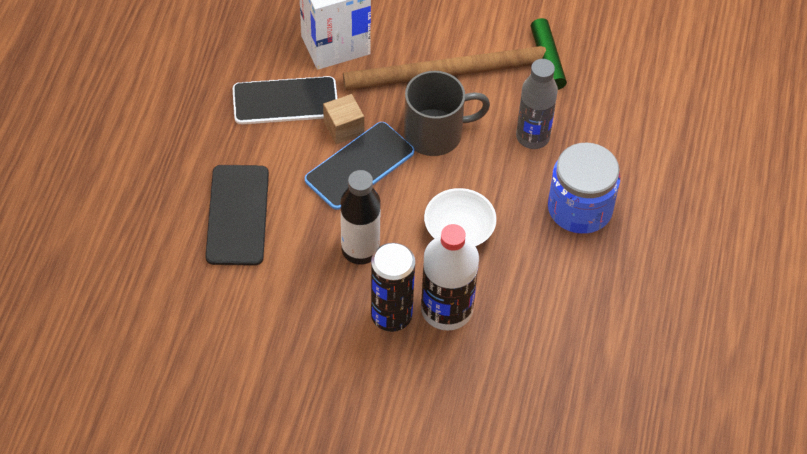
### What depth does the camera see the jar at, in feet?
7 ft

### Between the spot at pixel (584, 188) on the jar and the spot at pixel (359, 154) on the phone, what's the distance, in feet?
1.1 ft

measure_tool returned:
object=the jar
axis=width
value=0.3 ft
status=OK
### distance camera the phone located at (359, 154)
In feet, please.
7.9 ft

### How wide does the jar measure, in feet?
0.3 ft

